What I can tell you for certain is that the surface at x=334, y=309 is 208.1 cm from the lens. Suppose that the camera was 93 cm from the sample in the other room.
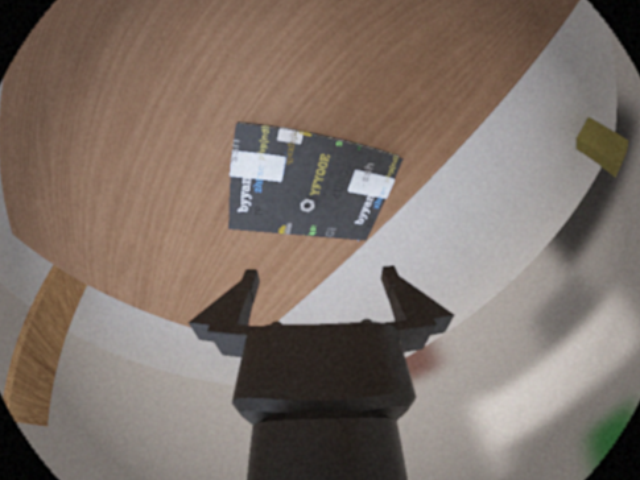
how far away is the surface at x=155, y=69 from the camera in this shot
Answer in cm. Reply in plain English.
14.9 cm from the camera.

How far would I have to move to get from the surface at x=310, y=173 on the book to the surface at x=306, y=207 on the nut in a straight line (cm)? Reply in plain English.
4.8 cm

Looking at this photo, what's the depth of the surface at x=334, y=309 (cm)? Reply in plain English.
That's 208.1 cm.

